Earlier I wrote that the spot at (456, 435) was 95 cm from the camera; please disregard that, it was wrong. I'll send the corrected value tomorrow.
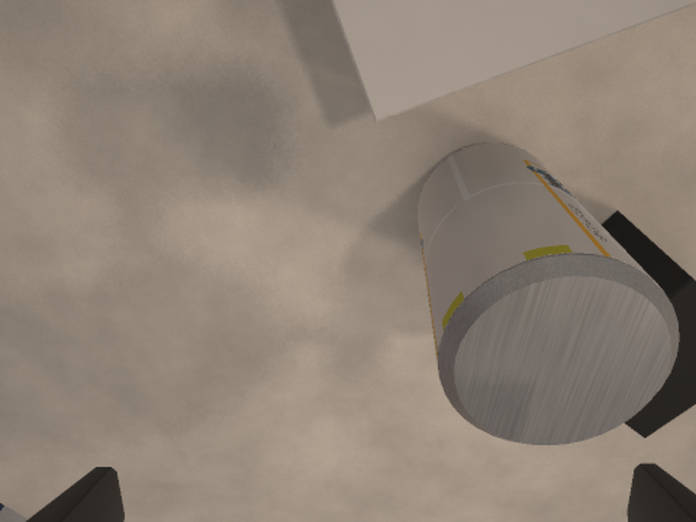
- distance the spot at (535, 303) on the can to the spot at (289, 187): 15 cm
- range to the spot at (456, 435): 31 cm
